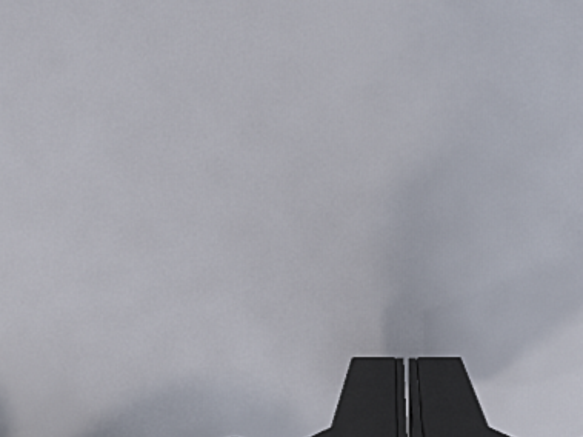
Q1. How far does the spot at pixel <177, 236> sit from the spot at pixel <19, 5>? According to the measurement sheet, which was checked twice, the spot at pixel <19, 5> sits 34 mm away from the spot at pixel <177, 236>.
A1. 34 mm

